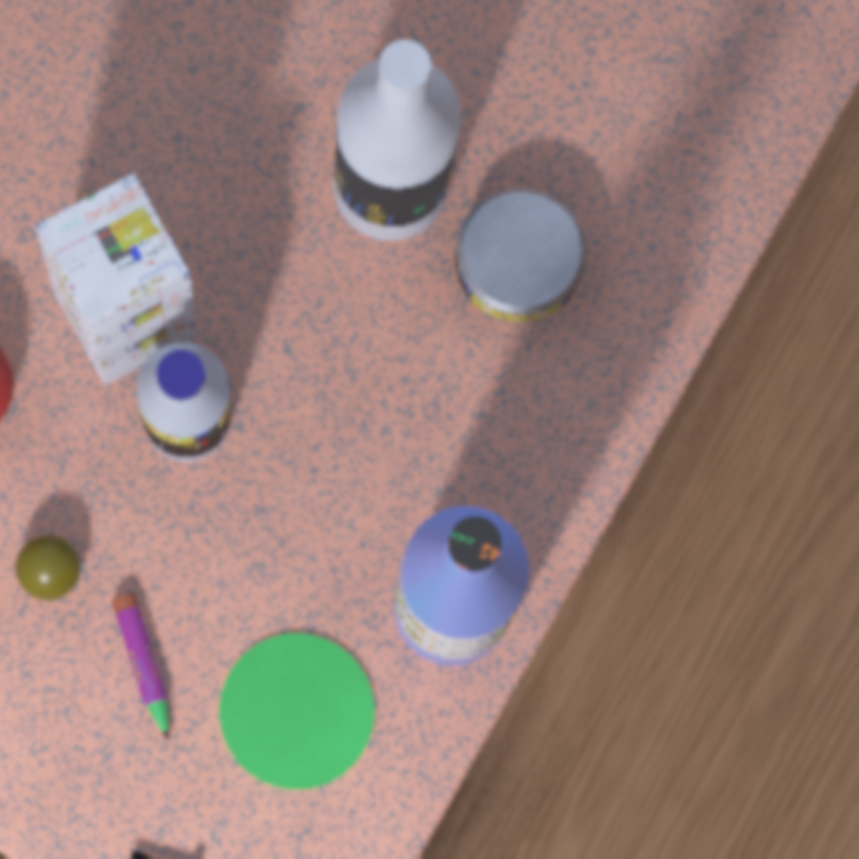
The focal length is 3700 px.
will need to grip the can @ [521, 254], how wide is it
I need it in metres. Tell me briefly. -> I'd say 0.08 meters.
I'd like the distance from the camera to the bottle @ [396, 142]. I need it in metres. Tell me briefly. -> It's 2.25 meters away.
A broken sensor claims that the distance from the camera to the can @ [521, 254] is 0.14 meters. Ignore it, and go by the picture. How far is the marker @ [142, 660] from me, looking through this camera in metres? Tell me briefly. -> Roughly 2.38 meters.
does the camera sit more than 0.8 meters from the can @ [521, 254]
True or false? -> True
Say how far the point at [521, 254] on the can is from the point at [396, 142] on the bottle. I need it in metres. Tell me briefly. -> My estimate is 0.2 meters.
